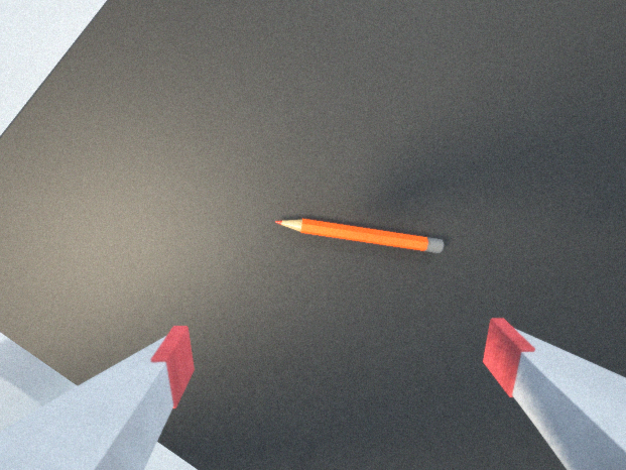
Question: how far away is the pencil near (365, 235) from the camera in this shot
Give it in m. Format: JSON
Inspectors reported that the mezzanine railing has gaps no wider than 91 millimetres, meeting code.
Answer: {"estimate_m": 0.194}

